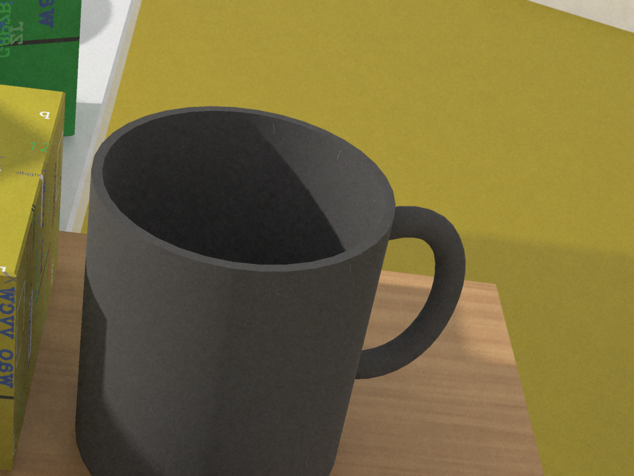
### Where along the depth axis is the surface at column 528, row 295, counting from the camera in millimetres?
1887 mm.

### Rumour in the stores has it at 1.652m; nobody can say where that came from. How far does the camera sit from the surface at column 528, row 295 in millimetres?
1887 mm.

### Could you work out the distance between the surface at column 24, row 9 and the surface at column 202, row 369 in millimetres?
235 mm.

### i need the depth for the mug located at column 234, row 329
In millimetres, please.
302 mm.

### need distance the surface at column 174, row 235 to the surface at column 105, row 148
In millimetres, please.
59 mm.

